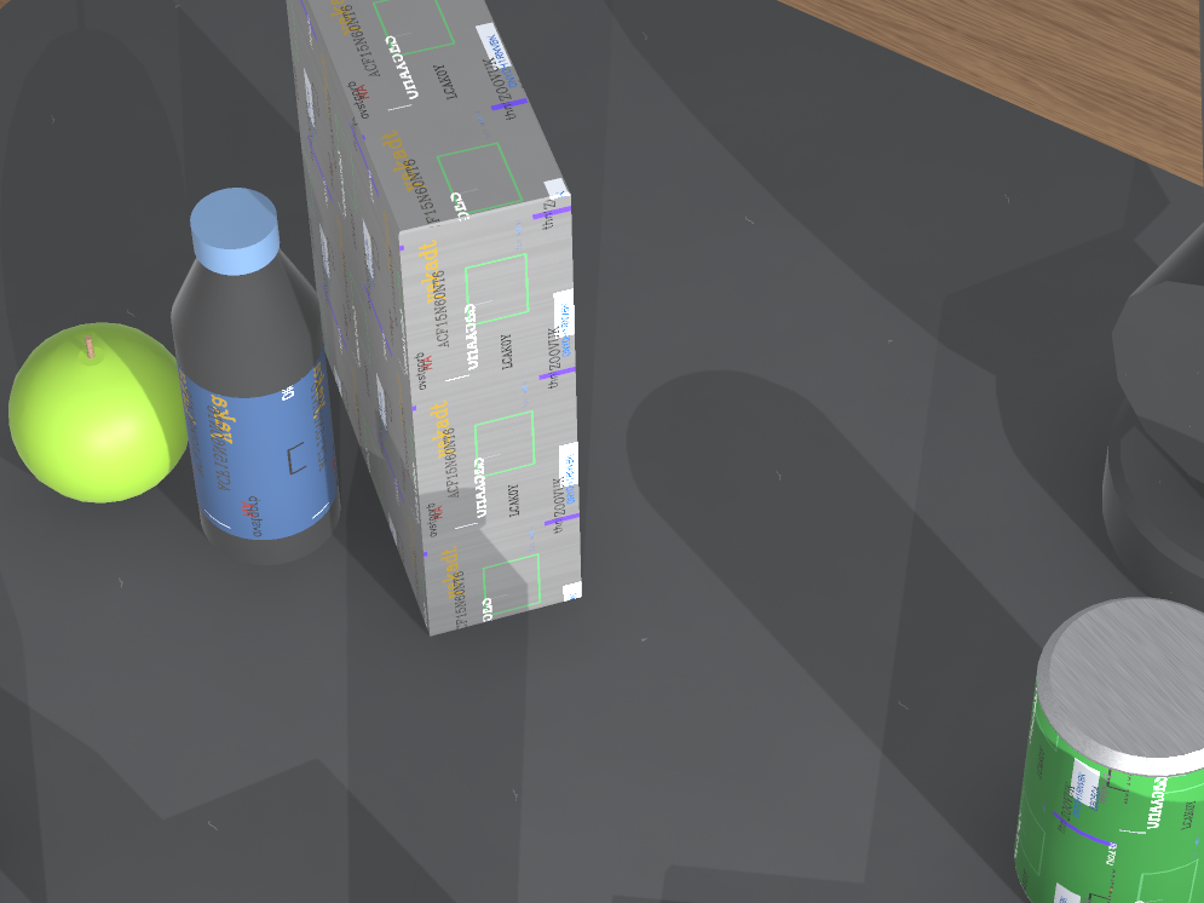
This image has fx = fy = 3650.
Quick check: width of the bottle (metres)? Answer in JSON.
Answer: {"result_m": 0.052}
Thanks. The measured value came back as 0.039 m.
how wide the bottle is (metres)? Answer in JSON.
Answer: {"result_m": 0.039}
